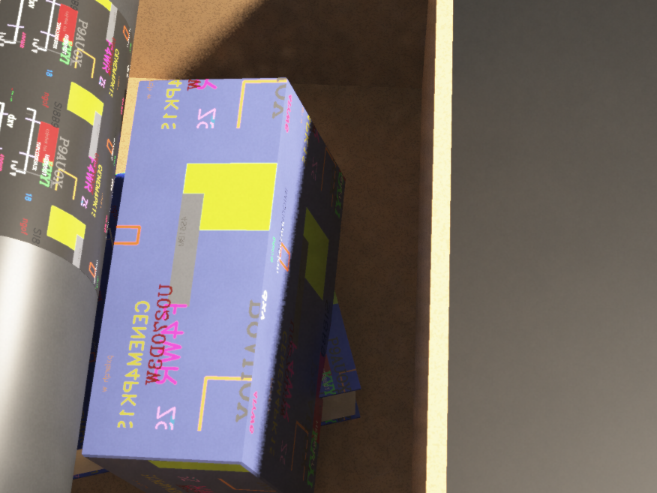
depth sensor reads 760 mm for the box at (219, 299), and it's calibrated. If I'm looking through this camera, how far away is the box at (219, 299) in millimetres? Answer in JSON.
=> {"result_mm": 760}
